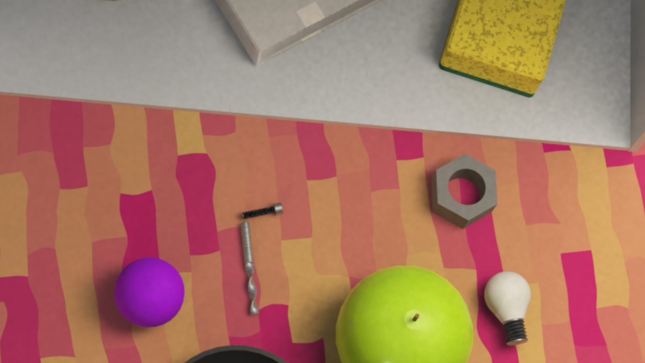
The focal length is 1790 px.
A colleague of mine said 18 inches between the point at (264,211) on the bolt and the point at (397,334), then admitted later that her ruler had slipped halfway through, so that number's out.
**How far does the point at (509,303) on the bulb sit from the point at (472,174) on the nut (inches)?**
3.6 inches.

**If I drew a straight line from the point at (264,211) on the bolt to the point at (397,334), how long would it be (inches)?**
5.4 inches.

